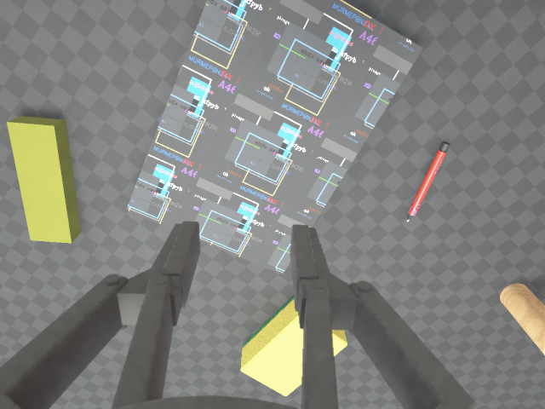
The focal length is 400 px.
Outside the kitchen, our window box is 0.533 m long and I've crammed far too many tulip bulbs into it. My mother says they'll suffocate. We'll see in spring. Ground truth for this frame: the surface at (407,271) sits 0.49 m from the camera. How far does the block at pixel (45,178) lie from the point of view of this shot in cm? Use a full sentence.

The block at pixel (45,178) sits 40.7 centimeters from the camera.

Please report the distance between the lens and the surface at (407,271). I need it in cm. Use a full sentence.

Seen from the camera, the surface at (407,271) lies at a depth of 49 centimeters.

